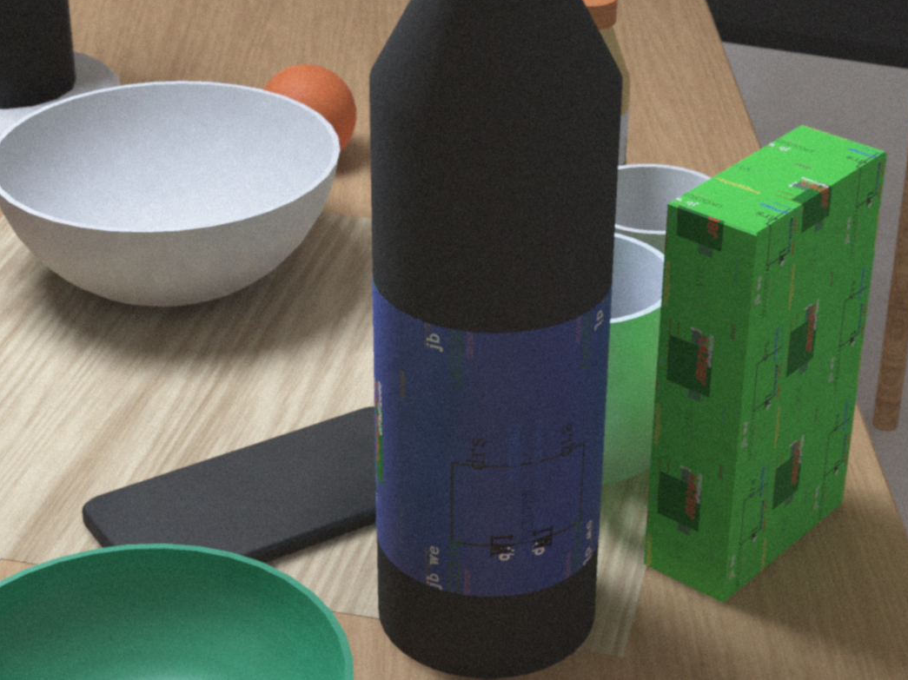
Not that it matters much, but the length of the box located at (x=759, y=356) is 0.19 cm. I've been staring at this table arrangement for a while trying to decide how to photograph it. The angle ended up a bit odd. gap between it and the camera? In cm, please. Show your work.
0.19 cm can't be right, so I'll go by the picture.
Real size ~ 18.9 cm
Endpoints: (723, 601), (782, 136)
Apparent size = sqrt((782 - 723)**2 + (601 - 136)**2) = 469 px
Focal length ~ 1980 px
Depth = focal length * real size / apparent size = 1980 * 18.9 / 469 = 79.8 cm
